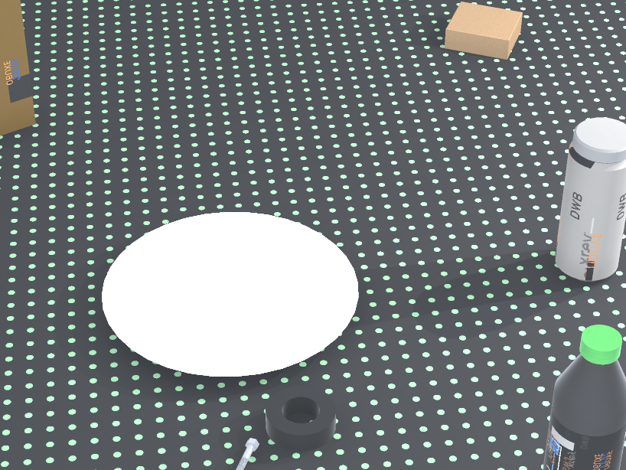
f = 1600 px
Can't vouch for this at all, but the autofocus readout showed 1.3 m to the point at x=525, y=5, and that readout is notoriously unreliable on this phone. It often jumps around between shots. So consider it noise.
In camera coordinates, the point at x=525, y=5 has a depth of 1.92 m.
